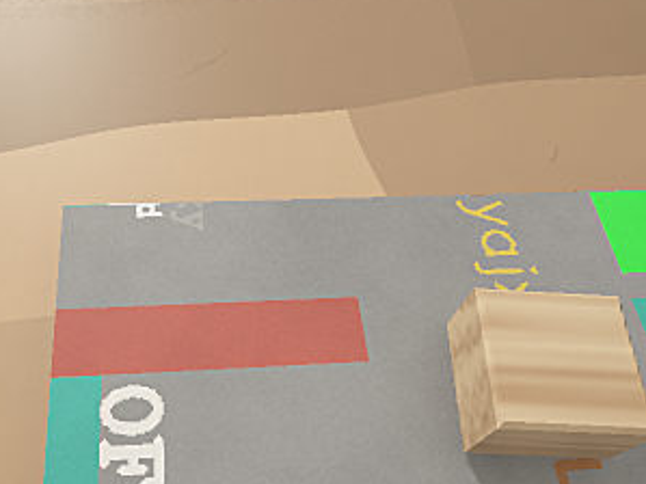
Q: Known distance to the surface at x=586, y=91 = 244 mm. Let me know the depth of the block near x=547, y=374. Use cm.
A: about 14.8 cm
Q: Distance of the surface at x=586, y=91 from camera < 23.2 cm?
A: no
